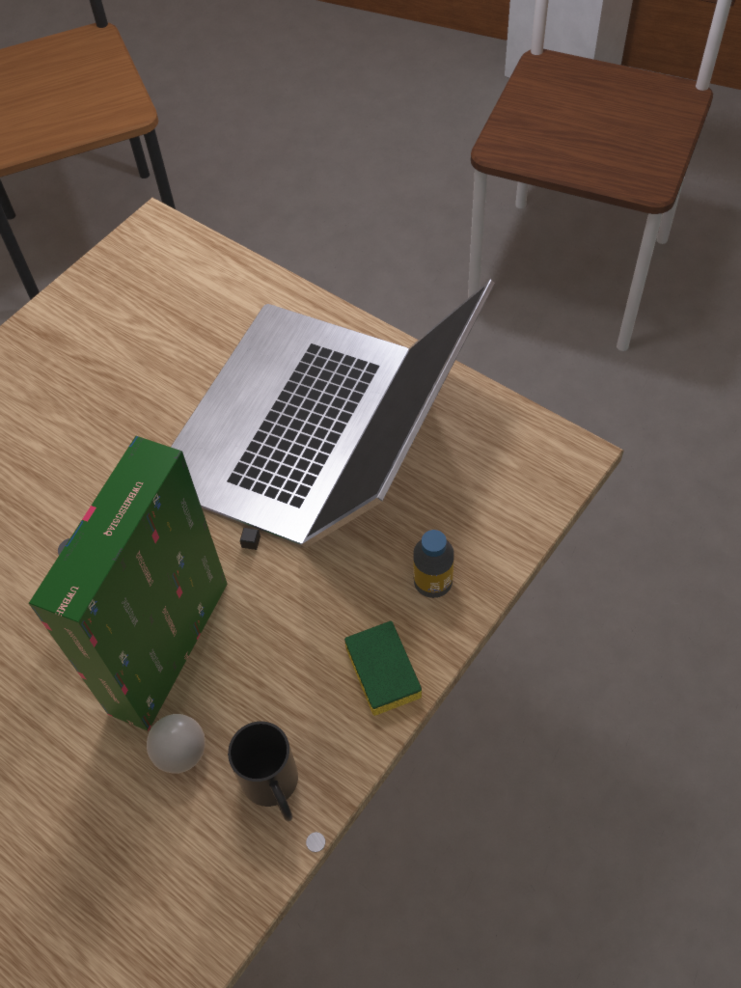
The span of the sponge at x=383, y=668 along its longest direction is 10 centimeters.
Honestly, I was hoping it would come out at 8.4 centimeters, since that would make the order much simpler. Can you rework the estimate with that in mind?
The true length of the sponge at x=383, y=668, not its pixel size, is 10 centimeters.
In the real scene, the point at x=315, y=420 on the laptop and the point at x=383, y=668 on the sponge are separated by 39.3 centimeters, point to point.
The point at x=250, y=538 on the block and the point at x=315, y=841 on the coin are 39.4 centimeters apart.
